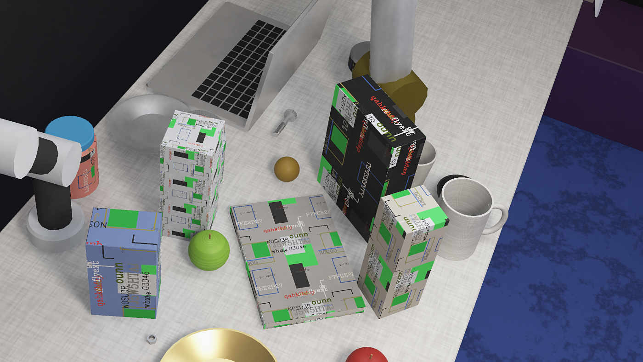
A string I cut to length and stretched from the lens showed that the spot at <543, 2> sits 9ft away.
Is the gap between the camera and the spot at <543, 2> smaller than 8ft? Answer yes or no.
no

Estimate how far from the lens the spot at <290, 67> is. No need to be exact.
7ft

